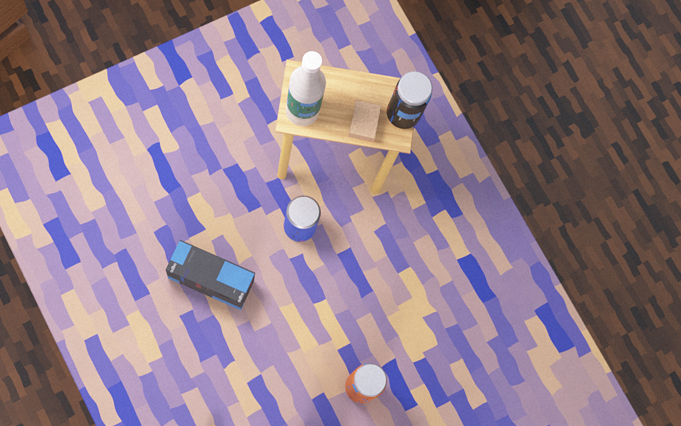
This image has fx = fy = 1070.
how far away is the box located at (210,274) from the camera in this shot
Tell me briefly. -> It's roughly 2.03 meters from the lens.
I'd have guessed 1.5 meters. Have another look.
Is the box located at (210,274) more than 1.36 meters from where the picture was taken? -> yep
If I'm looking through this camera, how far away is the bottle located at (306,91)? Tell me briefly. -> I'd estimate 1.74 meters.
